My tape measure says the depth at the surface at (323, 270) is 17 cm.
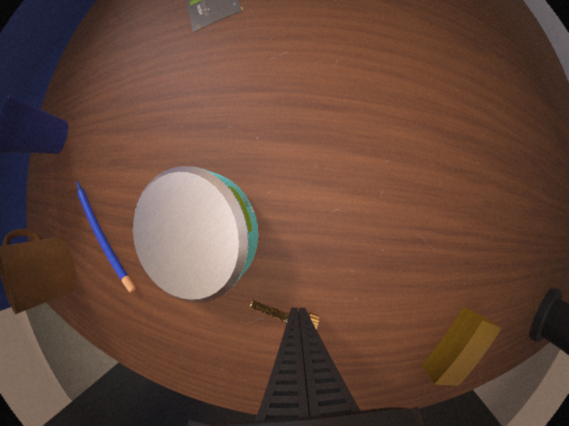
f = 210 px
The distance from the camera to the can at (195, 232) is 13 cm.
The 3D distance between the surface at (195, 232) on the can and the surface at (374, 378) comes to 24 cm.
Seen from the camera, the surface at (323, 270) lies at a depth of 17 cm.
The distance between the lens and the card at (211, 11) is 17 cm.
